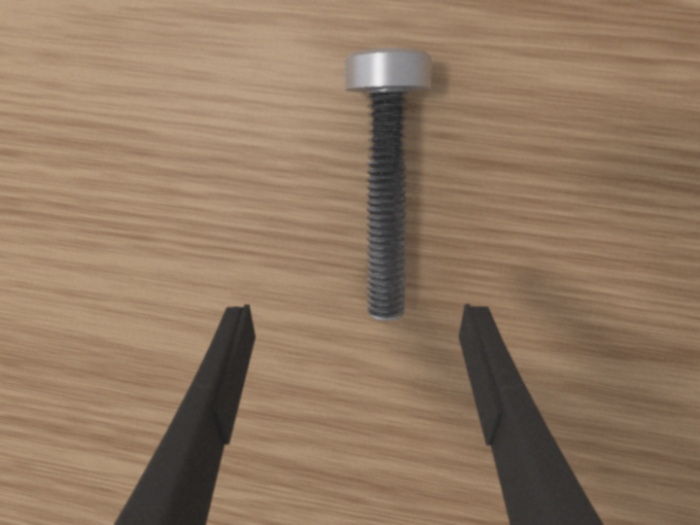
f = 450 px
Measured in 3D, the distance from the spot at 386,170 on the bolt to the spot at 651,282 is 15 cm.
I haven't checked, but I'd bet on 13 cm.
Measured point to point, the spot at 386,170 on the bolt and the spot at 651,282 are 15 cm apart.
